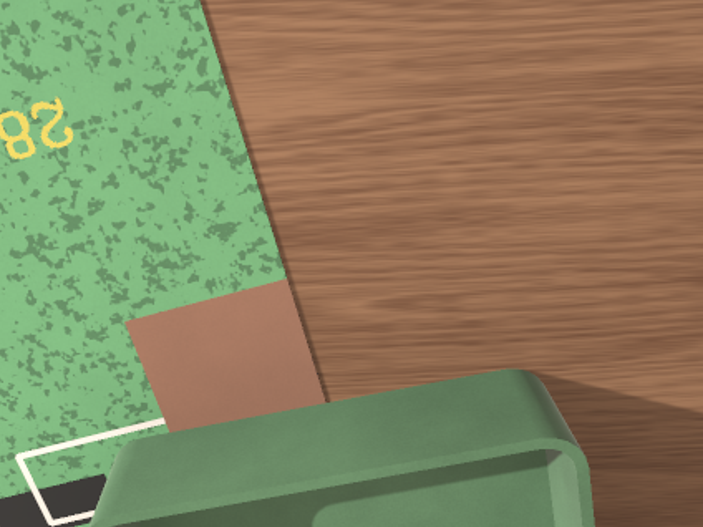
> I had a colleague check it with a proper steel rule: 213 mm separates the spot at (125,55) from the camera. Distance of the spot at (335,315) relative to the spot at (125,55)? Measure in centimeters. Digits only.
9.9
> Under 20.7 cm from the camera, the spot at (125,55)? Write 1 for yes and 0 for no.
0
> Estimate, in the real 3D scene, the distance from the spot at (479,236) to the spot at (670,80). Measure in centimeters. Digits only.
6.7
